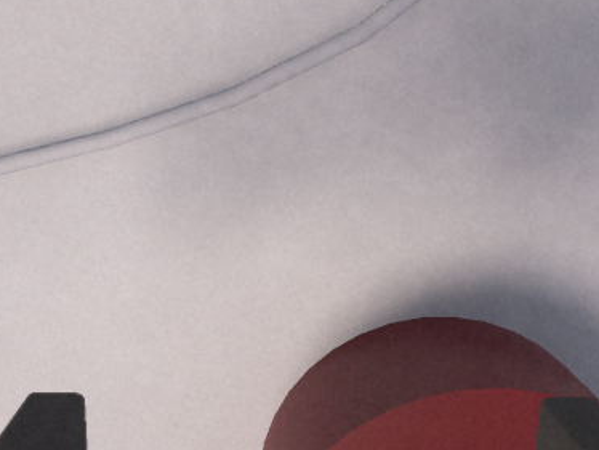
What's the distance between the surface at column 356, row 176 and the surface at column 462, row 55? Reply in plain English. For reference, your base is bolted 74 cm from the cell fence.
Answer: Around 4.5 cm, point to point.
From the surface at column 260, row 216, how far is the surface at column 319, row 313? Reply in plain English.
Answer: I get 3.5 cm.
